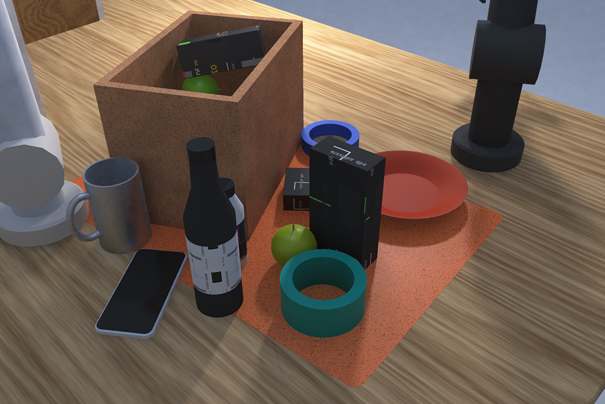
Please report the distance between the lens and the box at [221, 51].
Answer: 35.6in.
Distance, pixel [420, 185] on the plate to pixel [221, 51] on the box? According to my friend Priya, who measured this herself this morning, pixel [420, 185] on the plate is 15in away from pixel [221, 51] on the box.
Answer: 15in.
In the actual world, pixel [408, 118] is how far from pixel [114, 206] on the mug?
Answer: 24.2in.
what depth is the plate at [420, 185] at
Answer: 38.6in.
